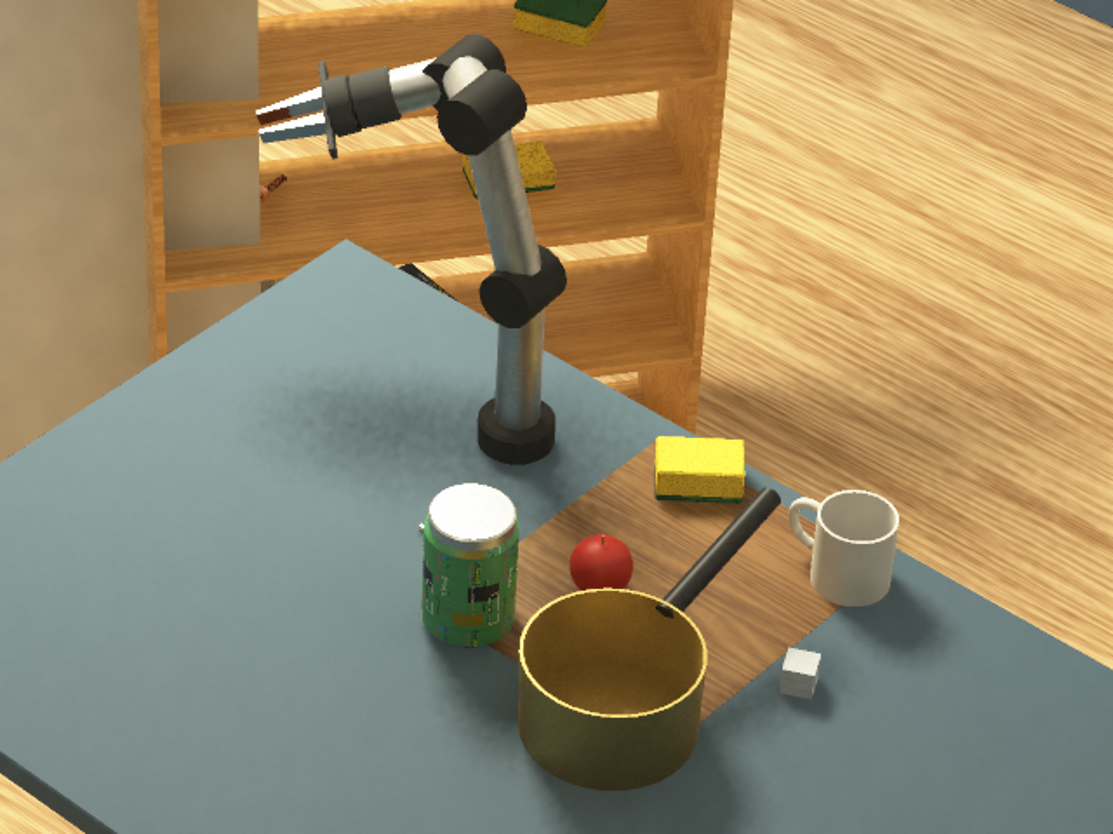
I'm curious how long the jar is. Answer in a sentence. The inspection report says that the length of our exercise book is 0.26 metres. The span of the jar along its longest direction is 0.15 metres.
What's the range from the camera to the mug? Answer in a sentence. The depth at the mug is 3.52 metres.
